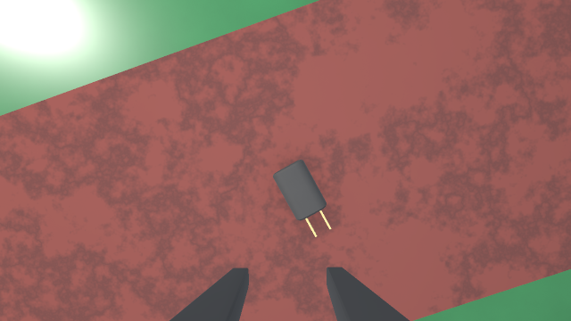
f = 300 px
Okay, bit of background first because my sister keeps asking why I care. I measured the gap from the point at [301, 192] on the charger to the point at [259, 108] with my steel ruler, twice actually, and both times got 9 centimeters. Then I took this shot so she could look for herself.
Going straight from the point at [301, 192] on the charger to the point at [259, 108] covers 9 centimeters.
